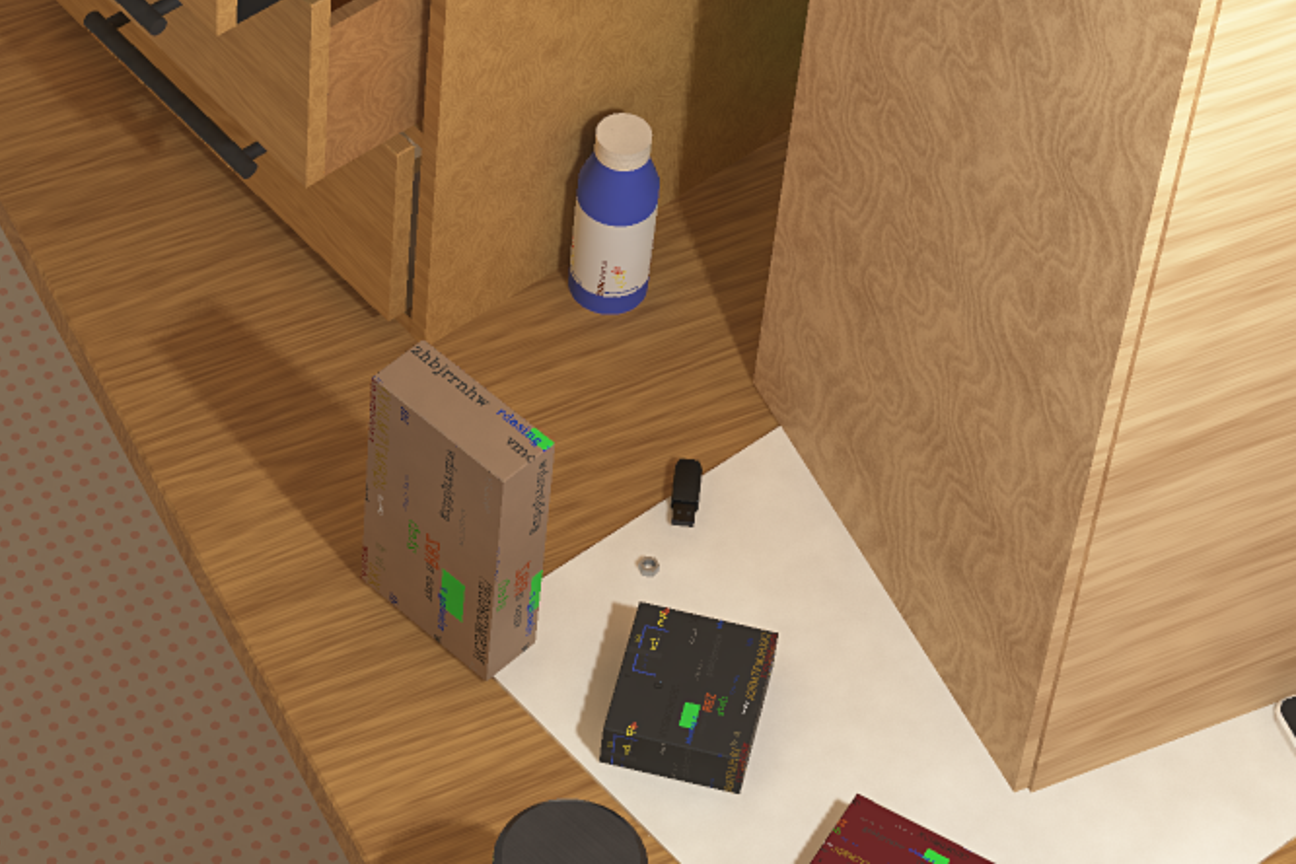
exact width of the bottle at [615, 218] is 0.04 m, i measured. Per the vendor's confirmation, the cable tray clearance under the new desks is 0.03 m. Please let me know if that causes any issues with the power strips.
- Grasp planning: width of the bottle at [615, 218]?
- Using the given value, 0.04 m.
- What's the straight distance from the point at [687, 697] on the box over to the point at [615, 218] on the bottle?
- 0.27 m
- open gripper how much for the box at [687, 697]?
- 0.07 m
